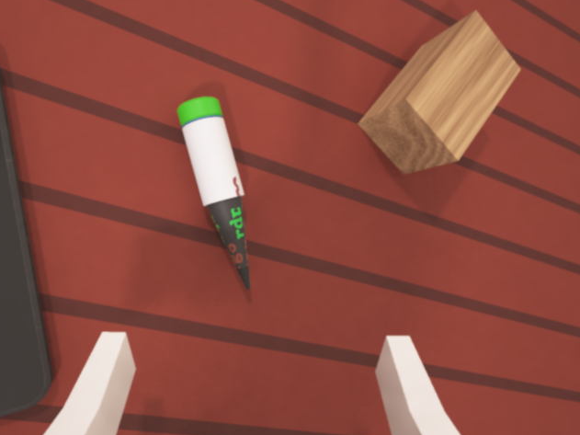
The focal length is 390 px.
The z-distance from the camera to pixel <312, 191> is 0.205 meters.
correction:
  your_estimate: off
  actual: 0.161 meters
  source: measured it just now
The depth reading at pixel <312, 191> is 0.161 meters.
